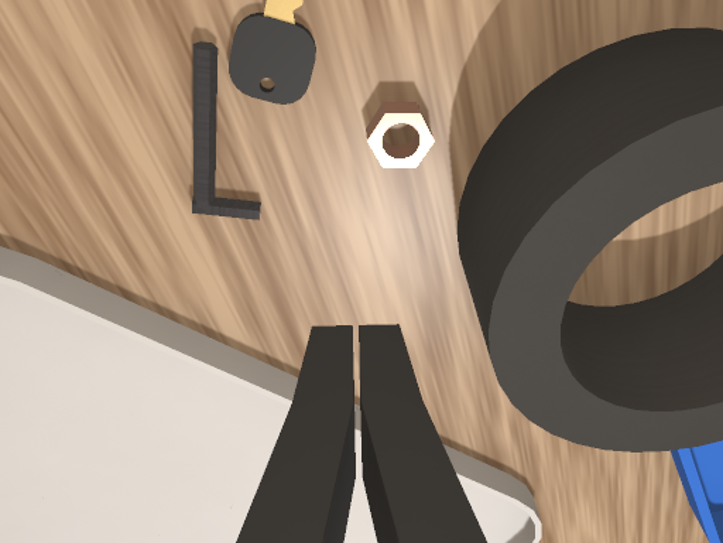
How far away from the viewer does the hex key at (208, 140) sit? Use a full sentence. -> The depth at the hex key at (208, 140) is 6.7in.
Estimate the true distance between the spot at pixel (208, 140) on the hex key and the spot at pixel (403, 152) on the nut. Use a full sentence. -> A string stretched from the spot at pixel (208, 140) on the hex key to the spot at pixel (403, 152) on the nut would measure 2.1in.
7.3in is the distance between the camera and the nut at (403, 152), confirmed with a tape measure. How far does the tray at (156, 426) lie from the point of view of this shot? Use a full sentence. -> The distance between the lens and the tray at (156, 426) is 10in.
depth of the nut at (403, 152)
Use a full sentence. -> The camera sees the nut at (403, 152) at a depth of 7.3in.
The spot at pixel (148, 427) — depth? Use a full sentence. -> The distance from the camera to the spot at pixel (148, 427) is 10in.
